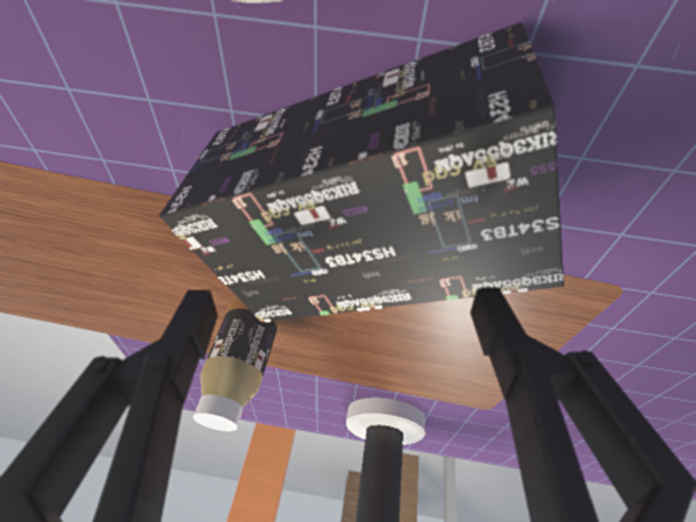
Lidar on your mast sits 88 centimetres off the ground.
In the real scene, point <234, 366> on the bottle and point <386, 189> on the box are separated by 19 centimetres, point to point.
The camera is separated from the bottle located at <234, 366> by 28 centimetres.
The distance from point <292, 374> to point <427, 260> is 30 centimetres.
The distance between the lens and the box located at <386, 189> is 14 centimetres.
